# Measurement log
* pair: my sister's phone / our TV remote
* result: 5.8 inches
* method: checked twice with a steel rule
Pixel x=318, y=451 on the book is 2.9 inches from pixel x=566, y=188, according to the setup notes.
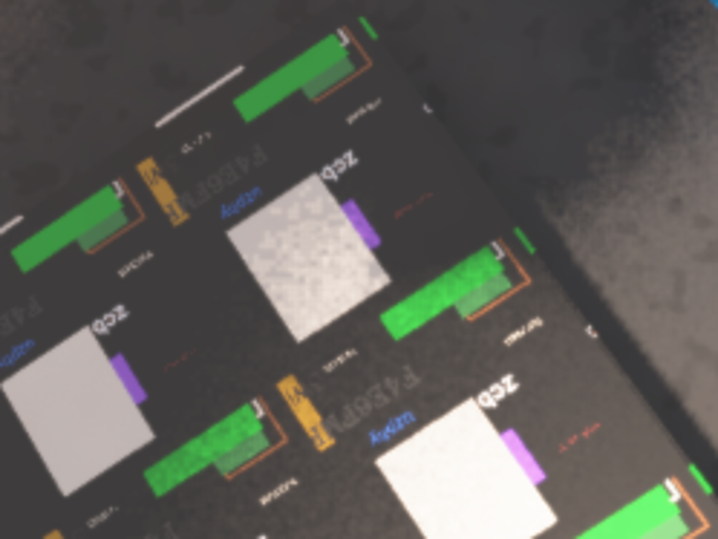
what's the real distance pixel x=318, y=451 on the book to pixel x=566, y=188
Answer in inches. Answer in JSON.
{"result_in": 2.9}

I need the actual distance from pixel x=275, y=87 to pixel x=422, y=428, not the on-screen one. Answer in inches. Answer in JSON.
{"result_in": 2.9}

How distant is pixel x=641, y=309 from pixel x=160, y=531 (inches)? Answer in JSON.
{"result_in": 4}

